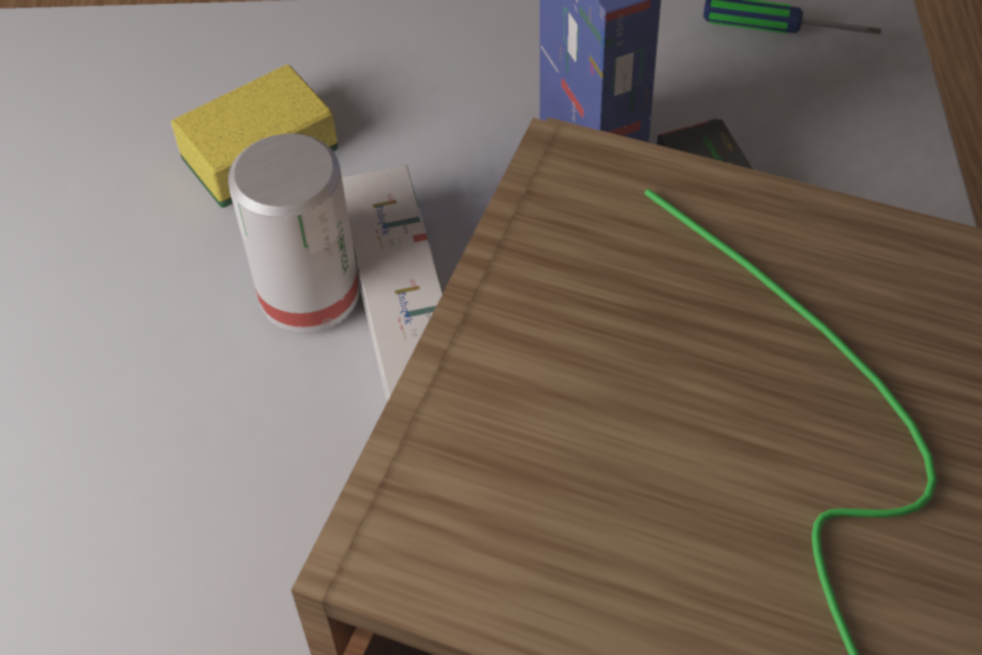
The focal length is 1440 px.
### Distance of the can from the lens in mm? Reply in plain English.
That's 843 mm.

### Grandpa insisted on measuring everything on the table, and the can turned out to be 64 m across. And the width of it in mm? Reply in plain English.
About 64 mm, going by the photo. Is 64 m a typo?

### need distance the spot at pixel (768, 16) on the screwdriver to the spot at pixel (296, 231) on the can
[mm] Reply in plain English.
~428 mm

